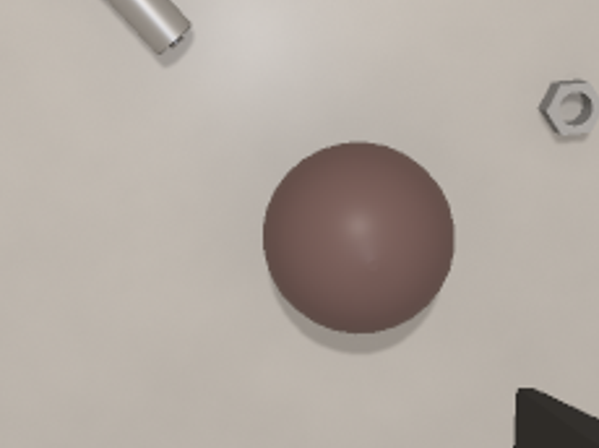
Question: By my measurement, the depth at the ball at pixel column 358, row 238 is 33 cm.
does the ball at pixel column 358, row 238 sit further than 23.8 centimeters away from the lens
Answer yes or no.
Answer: Yes.

